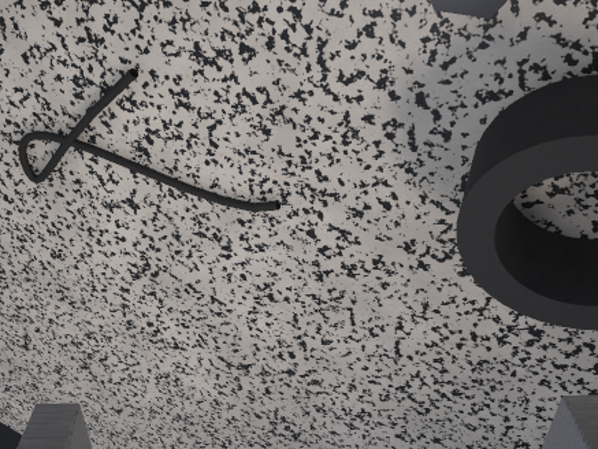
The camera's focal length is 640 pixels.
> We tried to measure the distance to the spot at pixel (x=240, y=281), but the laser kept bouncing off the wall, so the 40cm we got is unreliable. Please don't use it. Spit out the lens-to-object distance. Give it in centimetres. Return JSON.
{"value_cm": 45.8}
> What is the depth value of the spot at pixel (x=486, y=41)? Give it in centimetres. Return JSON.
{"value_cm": 29.1}
